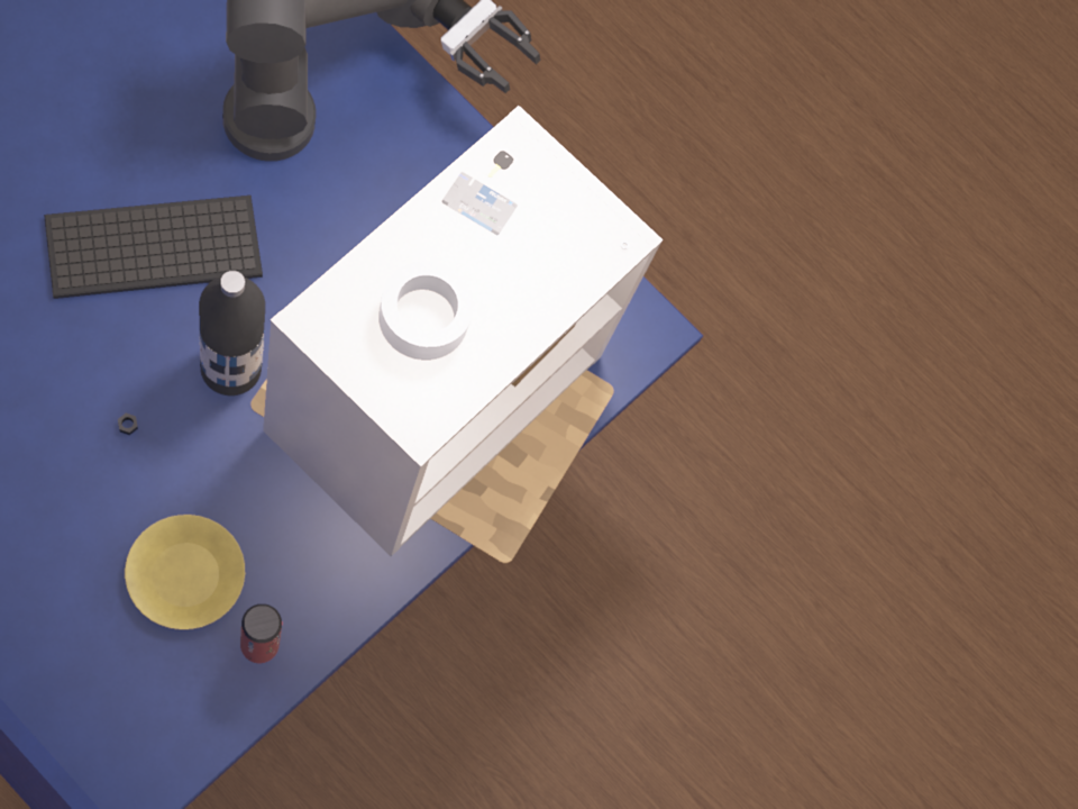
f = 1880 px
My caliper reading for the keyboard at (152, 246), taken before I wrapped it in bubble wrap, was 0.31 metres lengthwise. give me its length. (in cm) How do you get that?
Physical span ≈ 31.0 cm (as stated)
No estimate is needed, so the answer is 31.0 cm.
